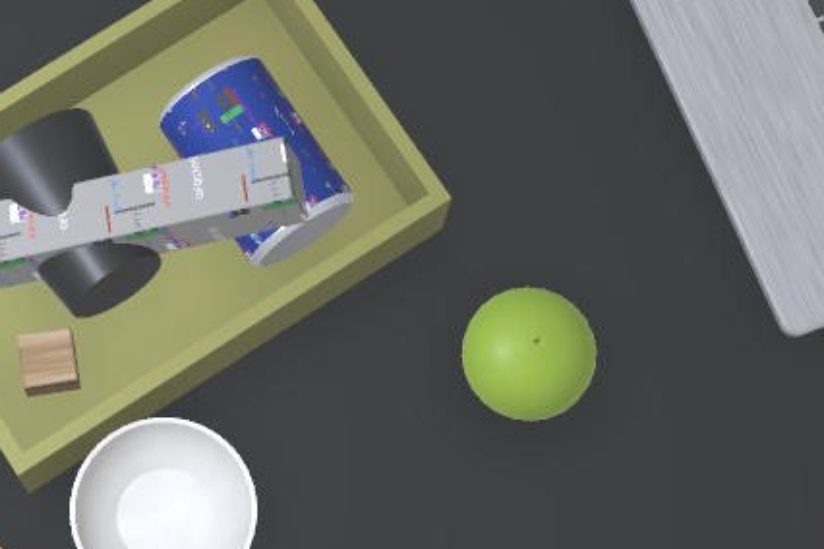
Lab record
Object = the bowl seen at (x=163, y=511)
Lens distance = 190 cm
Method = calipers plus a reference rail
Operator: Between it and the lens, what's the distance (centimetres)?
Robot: 190 centimeters
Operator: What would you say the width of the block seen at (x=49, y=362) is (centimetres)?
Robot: 4 centimeters
